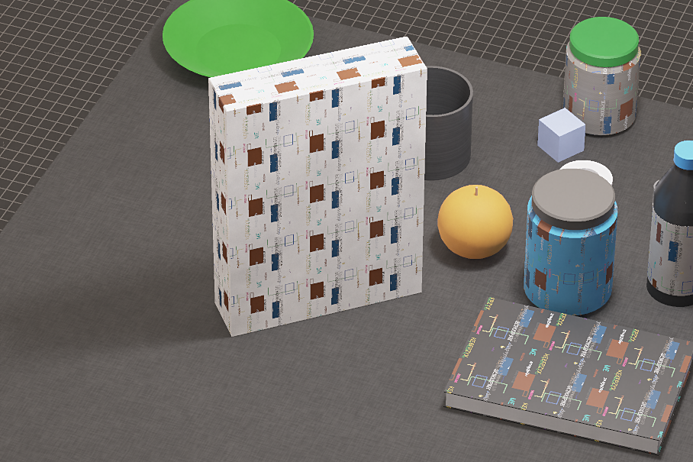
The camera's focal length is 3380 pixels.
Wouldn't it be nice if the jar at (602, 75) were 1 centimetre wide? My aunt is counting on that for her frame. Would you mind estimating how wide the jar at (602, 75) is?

8 centimetres

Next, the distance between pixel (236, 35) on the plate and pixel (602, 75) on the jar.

44 centimetres

